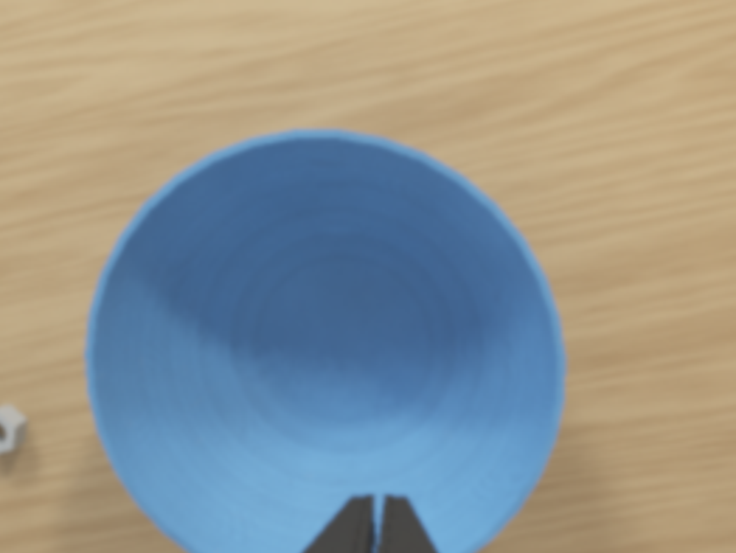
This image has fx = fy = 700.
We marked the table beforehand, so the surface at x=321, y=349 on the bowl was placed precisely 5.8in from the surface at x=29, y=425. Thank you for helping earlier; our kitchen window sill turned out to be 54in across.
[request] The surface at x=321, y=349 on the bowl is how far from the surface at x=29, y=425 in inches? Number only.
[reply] 5.8
